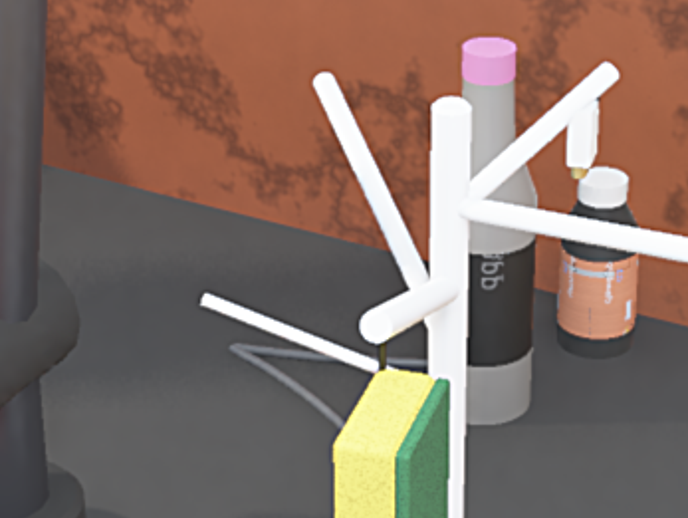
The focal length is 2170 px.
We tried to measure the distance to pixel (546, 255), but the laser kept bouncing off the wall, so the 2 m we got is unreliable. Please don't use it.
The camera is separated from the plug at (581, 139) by 0.992 m.
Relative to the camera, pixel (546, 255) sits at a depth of 1.528 m.
